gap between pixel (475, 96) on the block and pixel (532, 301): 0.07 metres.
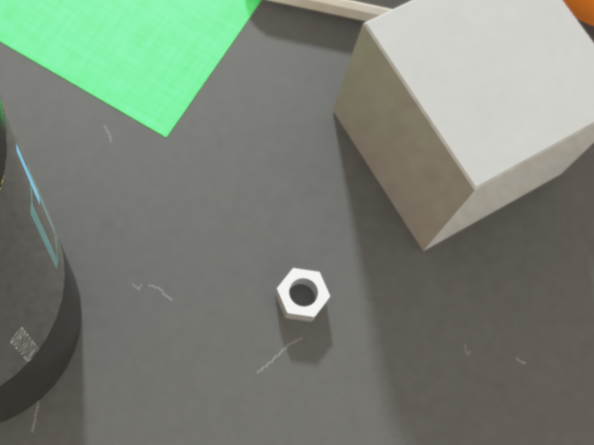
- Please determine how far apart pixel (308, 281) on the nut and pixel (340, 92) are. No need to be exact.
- 0.06 metres
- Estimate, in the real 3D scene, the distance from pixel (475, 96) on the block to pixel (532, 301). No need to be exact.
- 0.07 metres
